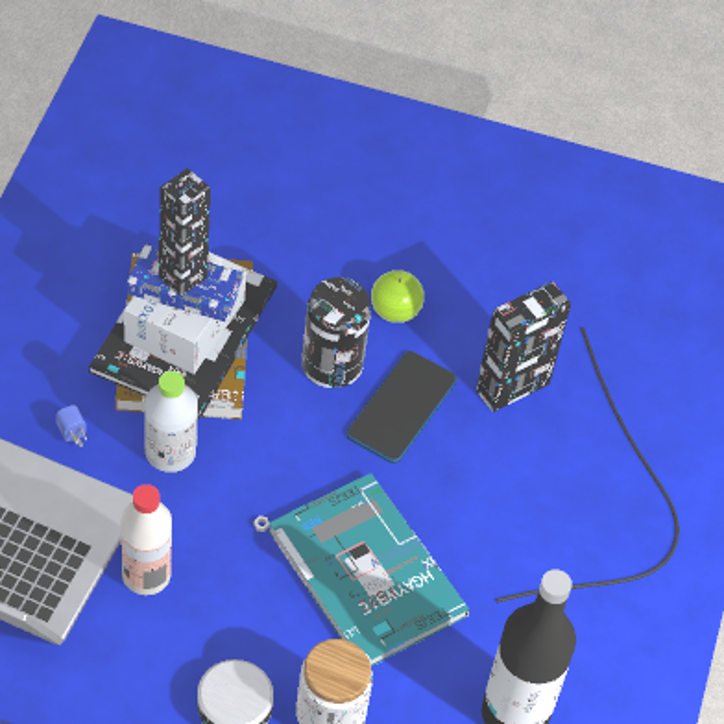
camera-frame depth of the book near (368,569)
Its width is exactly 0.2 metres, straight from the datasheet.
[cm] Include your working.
Actual size = 20.0 cm, as given
Edge pixels: (317, 604), (417, 536)
Size in the image = √((417 - 317)² + (604 - 536)²) = 121 px
Focal length ≈ 2120 px
Depth = focal length × actual size / size in the image = 2120 × 20.0 / 121 = 350.4 cm
